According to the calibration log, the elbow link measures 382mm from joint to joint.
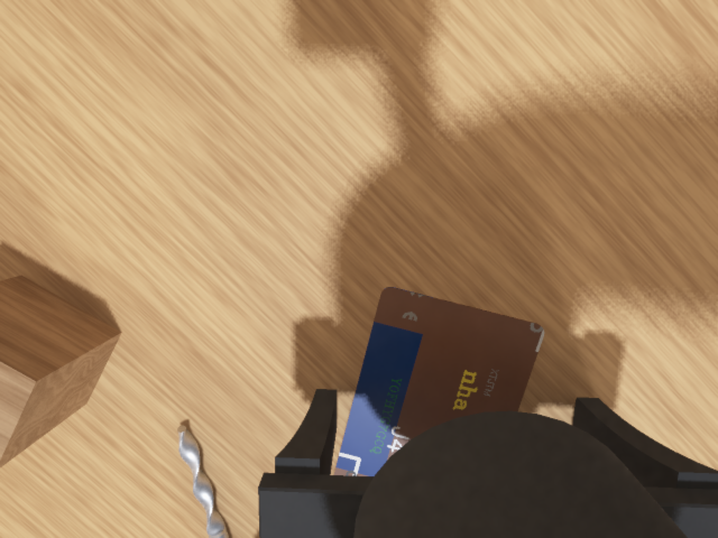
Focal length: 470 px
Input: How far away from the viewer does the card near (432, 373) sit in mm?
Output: 155mm
